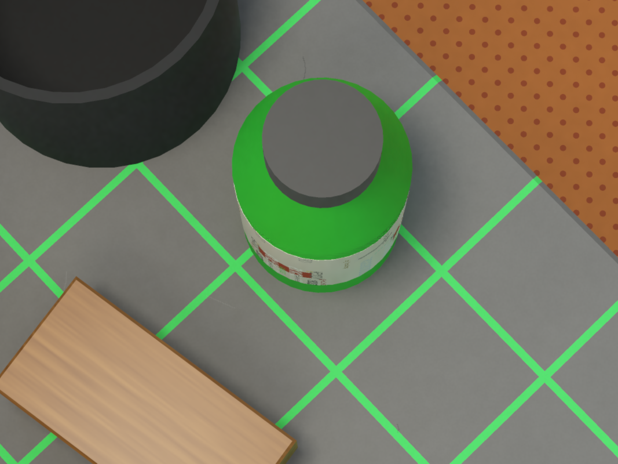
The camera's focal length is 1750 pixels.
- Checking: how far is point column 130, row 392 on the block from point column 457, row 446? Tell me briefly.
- Close to 10 centimetres.
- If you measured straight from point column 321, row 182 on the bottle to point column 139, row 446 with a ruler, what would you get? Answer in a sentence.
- It comes to 10 centimetres.
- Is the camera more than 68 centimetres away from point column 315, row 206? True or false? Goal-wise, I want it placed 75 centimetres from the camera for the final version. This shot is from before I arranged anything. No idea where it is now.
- false
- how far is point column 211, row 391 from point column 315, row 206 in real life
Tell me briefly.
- 7 centimetres or so.
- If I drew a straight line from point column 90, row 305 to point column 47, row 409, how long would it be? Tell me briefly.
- approx 3 centimetres
